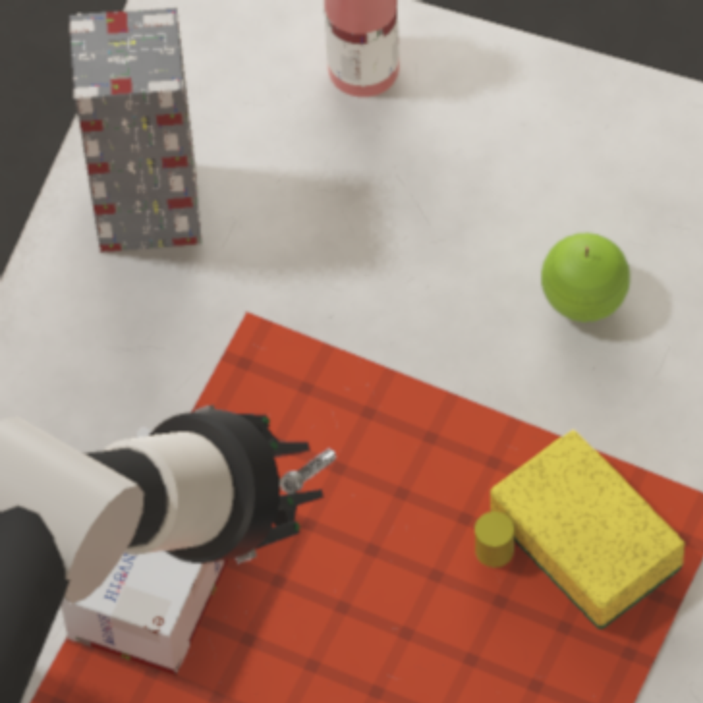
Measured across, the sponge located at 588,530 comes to 0.08 m.
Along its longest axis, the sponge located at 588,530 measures 0.11 m.
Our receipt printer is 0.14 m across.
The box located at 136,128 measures 0.07 m across.
